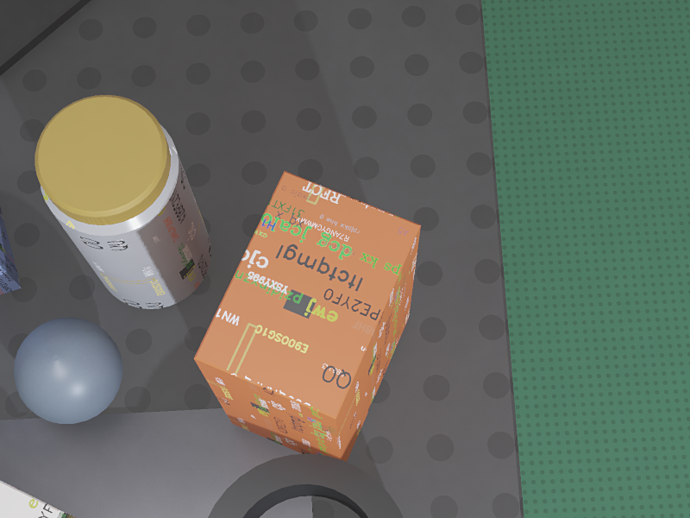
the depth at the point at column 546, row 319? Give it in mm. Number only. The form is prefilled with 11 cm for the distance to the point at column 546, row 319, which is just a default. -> 1535
